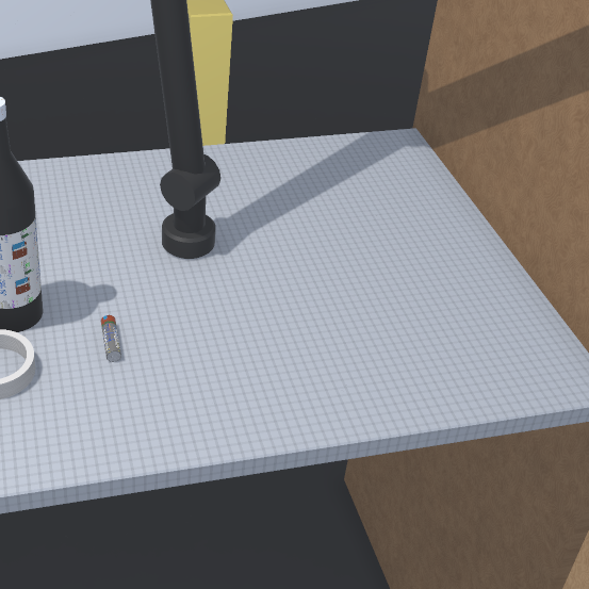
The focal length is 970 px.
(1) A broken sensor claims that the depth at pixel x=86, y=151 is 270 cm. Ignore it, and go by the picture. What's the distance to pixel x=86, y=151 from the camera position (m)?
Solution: 3.2
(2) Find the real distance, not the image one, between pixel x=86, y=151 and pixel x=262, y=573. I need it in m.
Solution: 1.685
